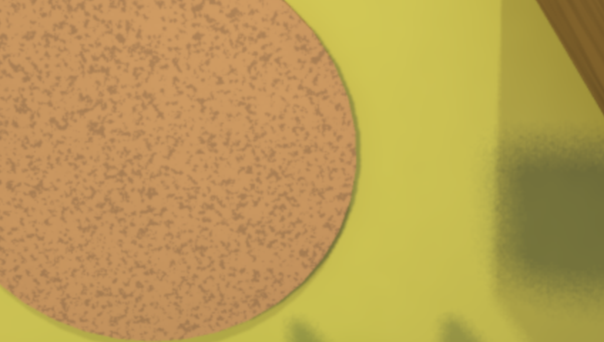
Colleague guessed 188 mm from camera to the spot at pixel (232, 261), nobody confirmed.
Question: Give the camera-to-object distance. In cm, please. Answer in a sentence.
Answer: The spot at pixel (232, 261) sits about 17.2 centimeters away.

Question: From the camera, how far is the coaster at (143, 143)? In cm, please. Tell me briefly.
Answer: Roughly 15.7 centimeters.

